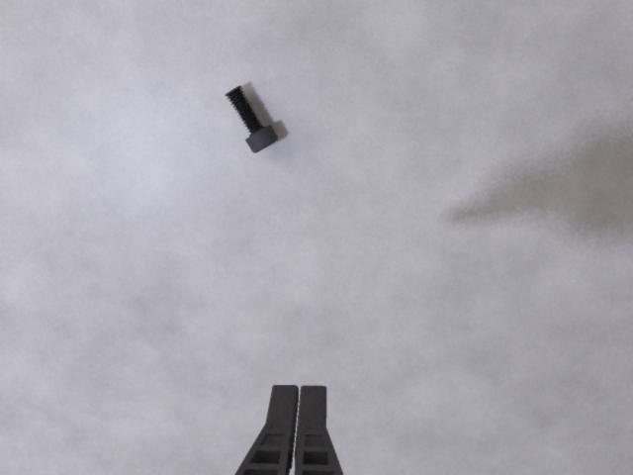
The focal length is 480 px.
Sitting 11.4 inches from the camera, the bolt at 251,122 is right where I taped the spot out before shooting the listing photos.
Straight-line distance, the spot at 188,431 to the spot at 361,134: 10.9 inches.
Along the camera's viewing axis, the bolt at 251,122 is 11.4 inches out.
